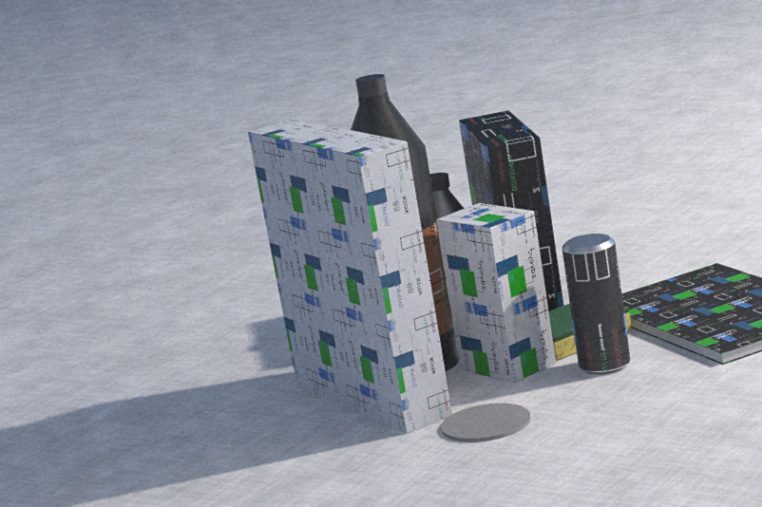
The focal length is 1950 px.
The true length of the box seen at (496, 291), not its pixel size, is 18 centimetres.
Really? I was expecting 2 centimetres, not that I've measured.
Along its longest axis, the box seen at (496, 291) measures 18 centimetres.
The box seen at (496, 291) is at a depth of 194 centimetres.
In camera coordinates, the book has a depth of 203 centimetres.
